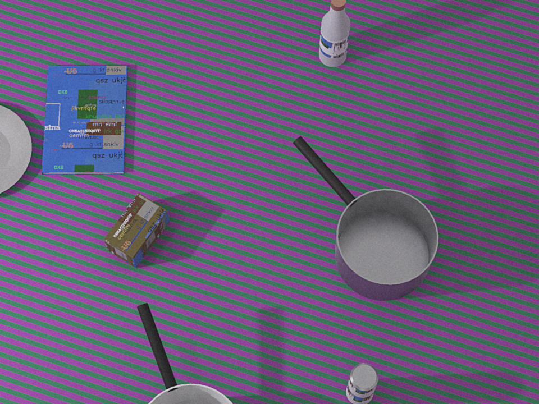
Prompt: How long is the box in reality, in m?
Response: 0.13 m

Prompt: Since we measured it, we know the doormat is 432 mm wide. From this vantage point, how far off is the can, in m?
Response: 2.46 m

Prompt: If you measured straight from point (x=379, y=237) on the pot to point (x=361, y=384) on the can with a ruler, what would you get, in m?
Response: 0.37 m

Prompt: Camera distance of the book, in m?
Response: 2.78 m

